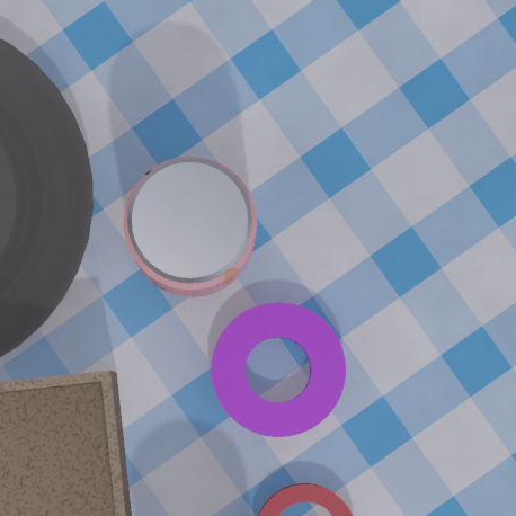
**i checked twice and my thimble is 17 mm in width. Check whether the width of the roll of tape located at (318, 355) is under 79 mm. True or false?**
True

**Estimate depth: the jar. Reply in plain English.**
The camera sees the jar at a depth of 1178 mm.

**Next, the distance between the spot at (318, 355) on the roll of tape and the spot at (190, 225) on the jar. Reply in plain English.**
From the spot at (318, 355) on the roll of tape to the spot at (190, 225) on the jar it is 125 mm.

